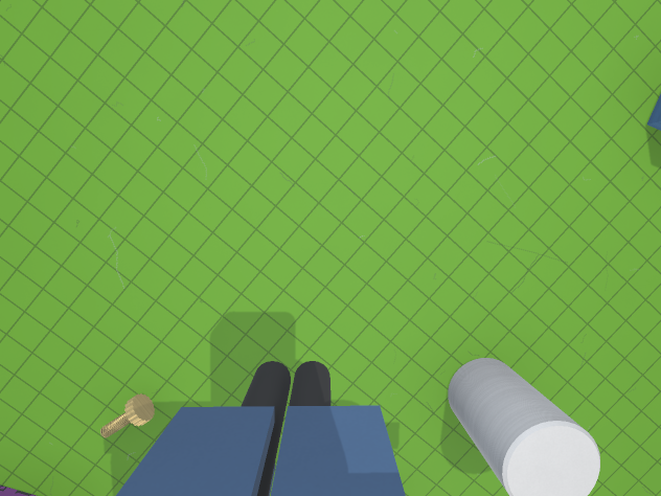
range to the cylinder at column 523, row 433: 0.13 m.
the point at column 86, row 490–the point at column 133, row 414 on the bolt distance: 0.064 m.
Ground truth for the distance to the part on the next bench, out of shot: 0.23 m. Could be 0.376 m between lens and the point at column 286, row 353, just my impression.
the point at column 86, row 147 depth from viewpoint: 0.165 m.
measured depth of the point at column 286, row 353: 0.181 m.
